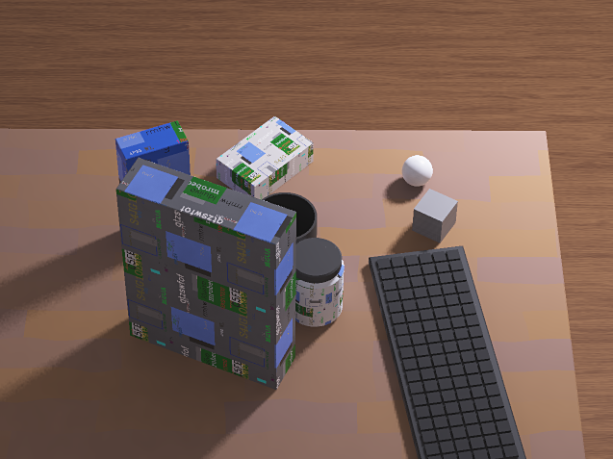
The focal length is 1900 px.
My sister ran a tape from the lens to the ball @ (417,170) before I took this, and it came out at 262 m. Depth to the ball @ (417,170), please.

That 262 m doesn't fit this picture. I'd estimate 262 cm.

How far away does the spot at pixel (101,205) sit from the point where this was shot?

Around 262 cm

